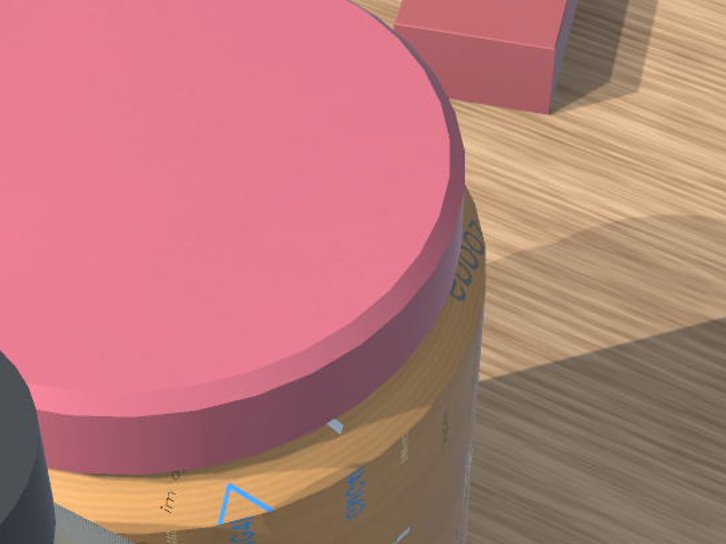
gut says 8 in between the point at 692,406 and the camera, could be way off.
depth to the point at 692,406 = 15 in
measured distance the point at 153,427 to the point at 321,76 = 2 in
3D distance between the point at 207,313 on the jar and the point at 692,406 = 7 in
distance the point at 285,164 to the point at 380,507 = 2 in
